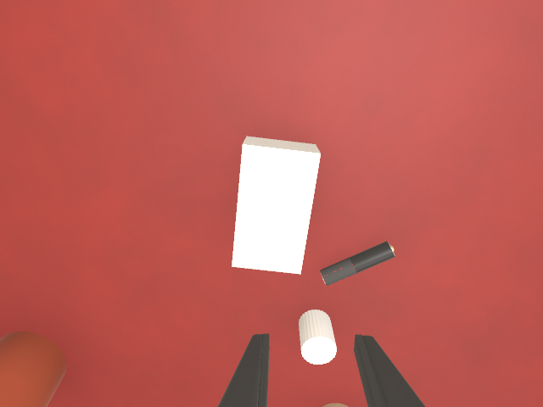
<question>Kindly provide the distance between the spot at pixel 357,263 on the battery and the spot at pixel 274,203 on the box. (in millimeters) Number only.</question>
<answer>67</answer>
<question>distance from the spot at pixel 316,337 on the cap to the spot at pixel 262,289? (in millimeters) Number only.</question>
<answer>44</answer>
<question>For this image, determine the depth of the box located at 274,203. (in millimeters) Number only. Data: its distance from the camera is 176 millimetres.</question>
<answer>176</answer>
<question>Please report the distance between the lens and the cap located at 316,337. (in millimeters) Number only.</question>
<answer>205</answer>
